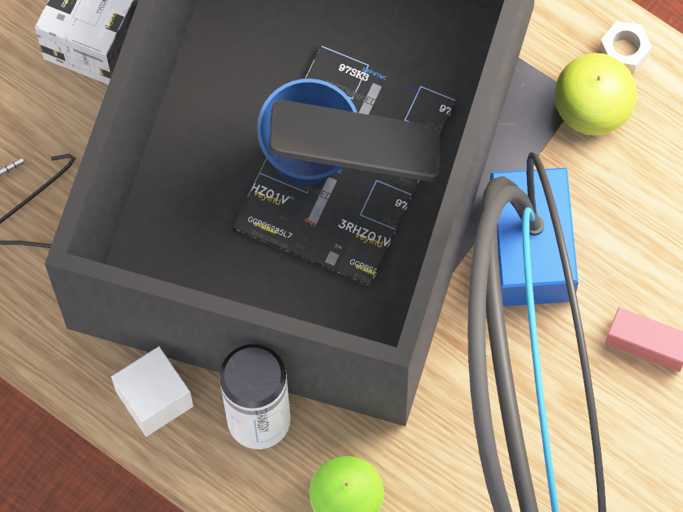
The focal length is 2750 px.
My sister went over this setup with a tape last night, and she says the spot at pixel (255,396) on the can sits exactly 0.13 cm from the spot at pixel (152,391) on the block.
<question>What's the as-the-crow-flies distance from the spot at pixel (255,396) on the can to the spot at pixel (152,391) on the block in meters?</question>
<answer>About 0.13 m, going by the photo. Is 0.13 cm a typo?</answer>
